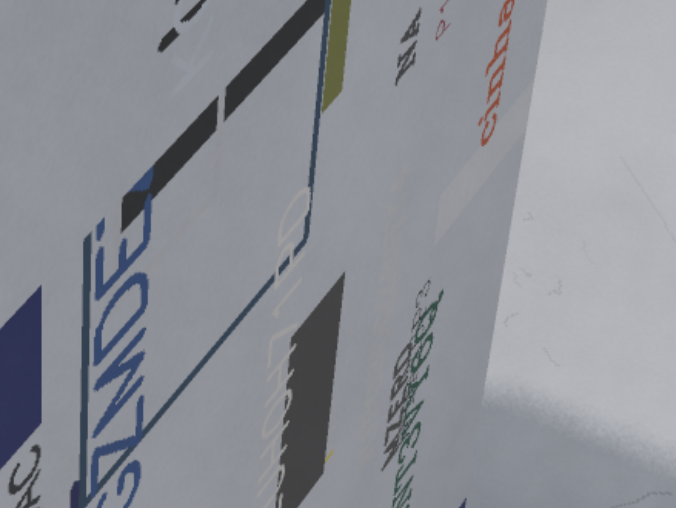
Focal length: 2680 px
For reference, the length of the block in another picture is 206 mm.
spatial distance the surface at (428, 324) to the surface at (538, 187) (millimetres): 135
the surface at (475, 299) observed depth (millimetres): 388
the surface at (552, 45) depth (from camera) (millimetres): 533
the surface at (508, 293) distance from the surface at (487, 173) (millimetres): 113
